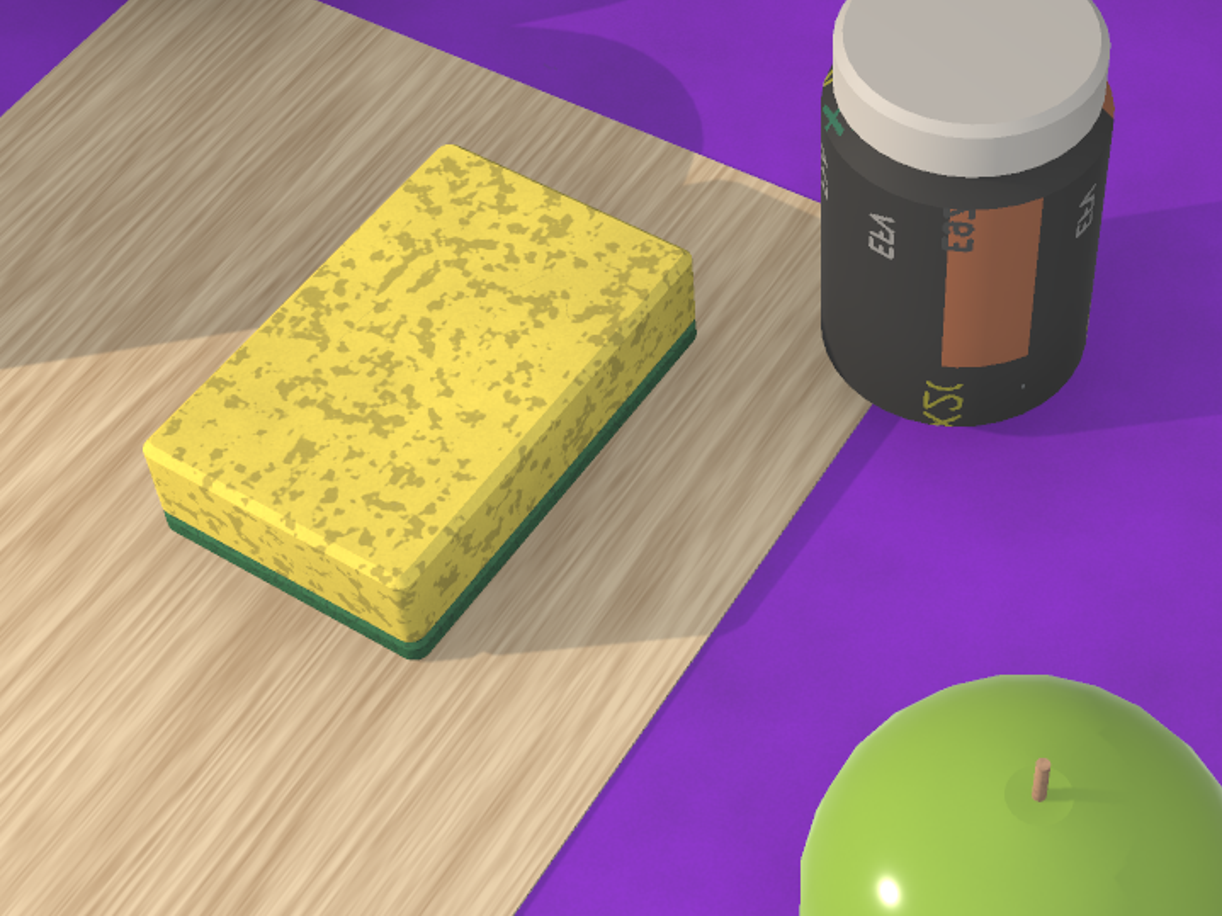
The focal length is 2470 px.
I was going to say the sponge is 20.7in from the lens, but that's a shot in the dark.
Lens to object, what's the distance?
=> Approx. 21.1in
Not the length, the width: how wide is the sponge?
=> Approx. 3in
